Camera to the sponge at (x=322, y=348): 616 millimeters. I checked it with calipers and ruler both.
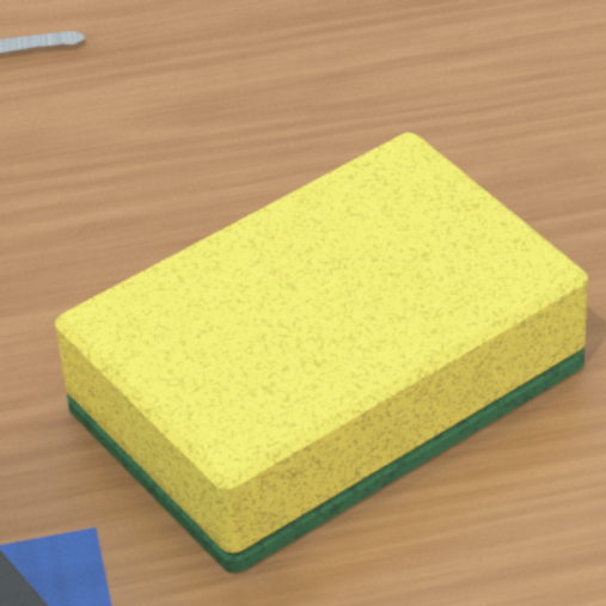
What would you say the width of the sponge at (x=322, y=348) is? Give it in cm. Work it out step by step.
Distance from the camera = 61.6 cm (your figure)
Edge pixels: (251, 214), (406, 473)
Span in pixels = sqrt((406 - 251)^2 + (473 - 214)^2) = 302 px
Focal length ≈ 2760 px
True span = distance from the camera * span in pixels / focal length = 61.6 * 302 / 2760 = 6.7 cm
